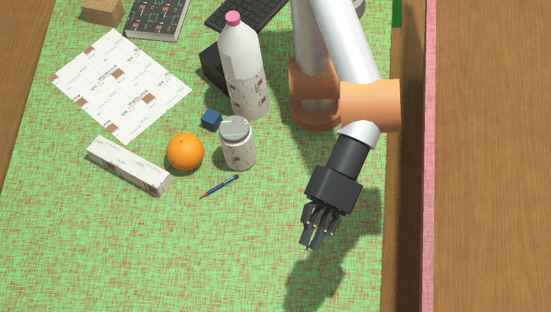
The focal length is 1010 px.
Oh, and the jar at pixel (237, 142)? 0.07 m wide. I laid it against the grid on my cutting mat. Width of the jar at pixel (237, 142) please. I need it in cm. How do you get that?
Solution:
Real span = 7.0 cm (from the question)
No estimate is needed, so the answer is 7.0 cm.
